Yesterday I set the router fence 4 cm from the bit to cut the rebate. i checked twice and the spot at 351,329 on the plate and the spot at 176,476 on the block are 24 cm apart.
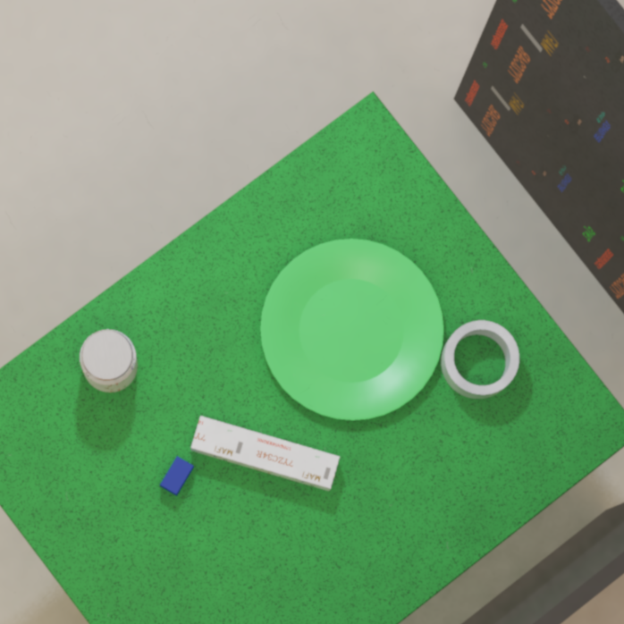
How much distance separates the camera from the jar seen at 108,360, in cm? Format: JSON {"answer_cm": 230}
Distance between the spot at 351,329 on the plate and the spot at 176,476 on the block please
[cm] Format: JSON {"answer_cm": 24}
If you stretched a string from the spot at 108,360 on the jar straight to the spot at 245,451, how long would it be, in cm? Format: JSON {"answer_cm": 17}
